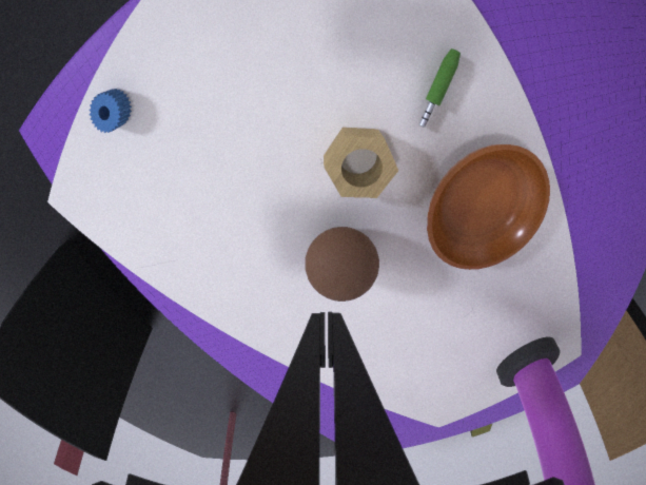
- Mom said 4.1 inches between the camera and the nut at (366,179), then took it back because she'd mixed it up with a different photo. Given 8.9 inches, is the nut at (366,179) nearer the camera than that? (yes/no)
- Yes.
